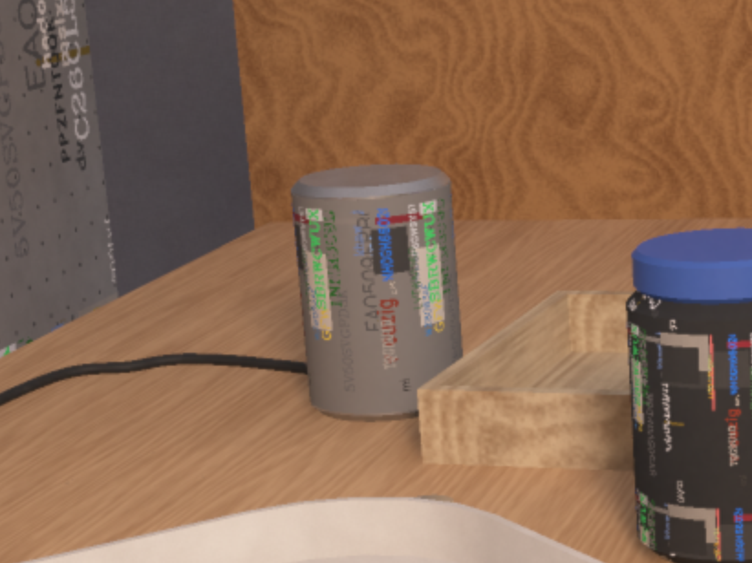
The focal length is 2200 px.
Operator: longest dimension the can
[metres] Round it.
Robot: 0.12 m.
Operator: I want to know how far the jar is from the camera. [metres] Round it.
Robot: 0.78 m.
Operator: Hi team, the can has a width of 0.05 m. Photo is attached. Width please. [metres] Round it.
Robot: 0.05 m.
